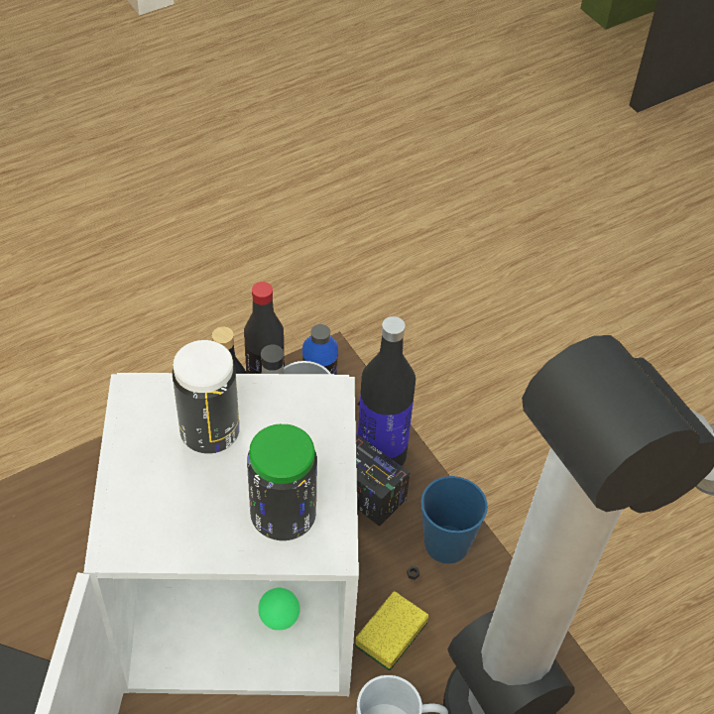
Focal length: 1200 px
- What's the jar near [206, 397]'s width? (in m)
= 0.07
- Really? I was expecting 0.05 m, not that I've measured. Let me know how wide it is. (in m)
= 0.07
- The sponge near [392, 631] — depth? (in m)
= 1.62
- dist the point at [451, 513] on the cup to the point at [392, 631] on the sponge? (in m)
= 0.2
